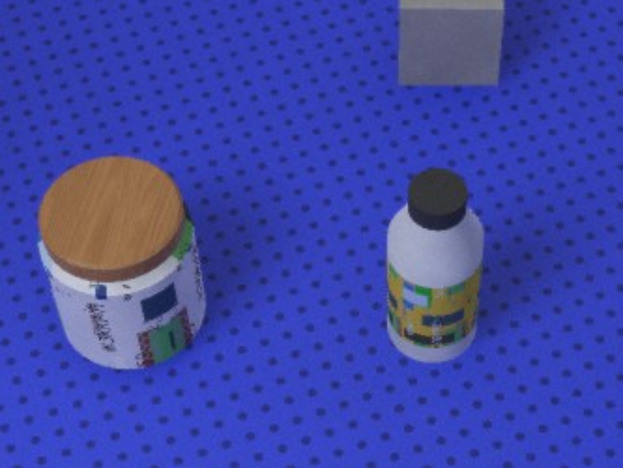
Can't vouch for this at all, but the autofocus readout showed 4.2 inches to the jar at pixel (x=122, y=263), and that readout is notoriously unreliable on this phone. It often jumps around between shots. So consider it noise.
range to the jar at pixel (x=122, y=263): 30.8 inches
